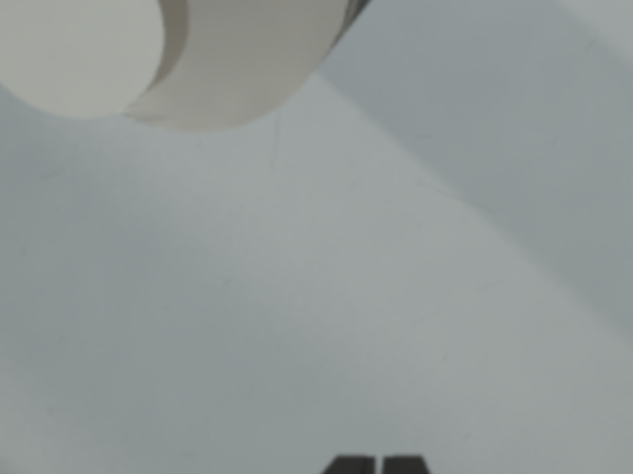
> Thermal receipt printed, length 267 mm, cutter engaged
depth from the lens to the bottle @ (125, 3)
151 mm
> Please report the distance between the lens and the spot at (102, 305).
382 mm
